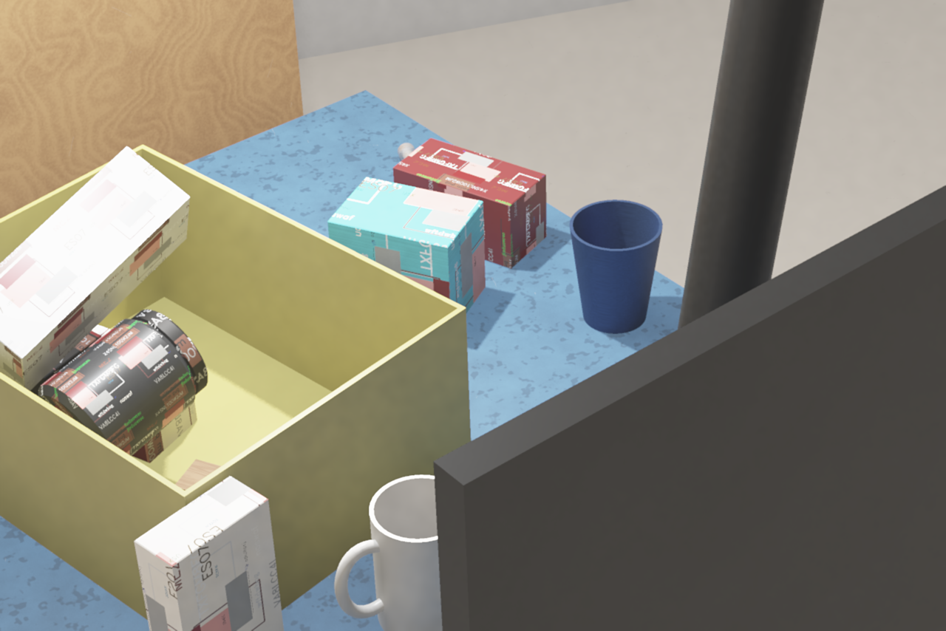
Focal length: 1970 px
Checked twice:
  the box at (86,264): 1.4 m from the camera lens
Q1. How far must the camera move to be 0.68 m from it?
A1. That would be 0.72 m.

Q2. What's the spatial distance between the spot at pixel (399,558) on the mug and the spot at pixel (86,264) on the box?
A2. 0.32 m

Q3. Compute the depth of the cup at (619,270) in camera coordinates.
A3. 1.57 m from the camera.

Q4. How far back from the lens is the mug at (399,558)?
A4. The camera is 1.3 m from the mug at (399,558).

